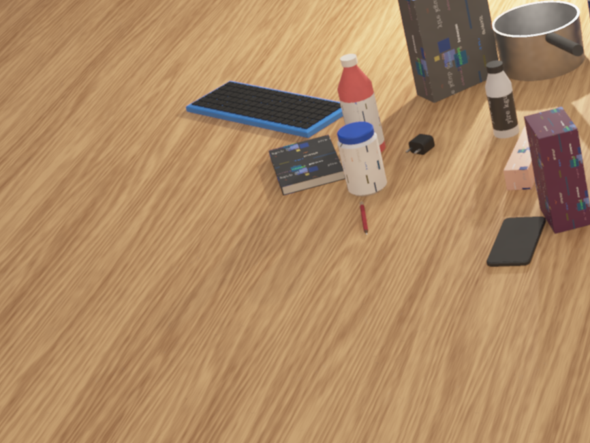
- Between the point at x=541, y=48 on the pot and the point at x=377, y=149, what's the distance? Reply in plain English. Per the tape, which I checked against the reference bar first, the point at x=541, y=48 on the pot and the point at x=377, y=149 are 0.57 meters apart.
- I'll go with the given 0.57 meters.
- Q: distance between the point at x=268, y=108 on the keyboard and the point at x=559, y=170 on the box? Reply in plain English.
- 1.06 meters
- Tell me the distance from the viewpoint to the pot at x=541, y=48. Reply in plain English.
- That's 4.05 meters.
